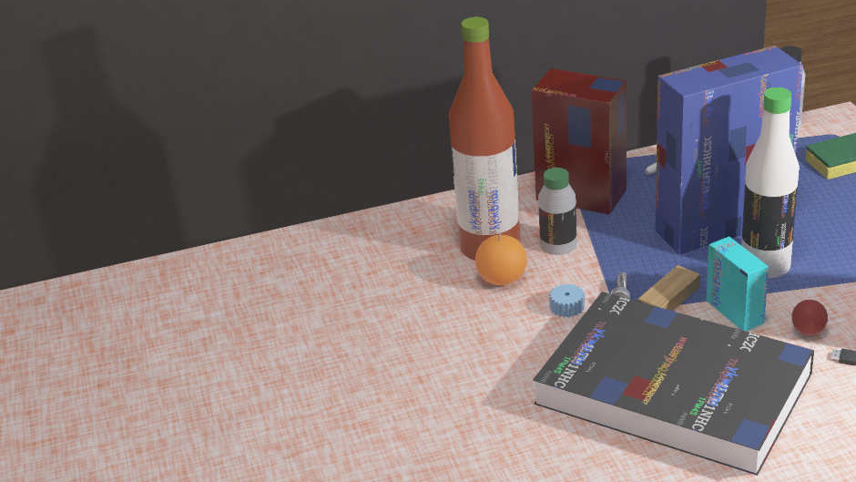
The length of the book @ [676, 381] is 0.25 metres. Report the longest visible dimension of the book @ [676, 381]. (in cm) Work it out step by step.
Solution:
Physical size = 25.0 cm (as stated)
Answer: 25.0 cm
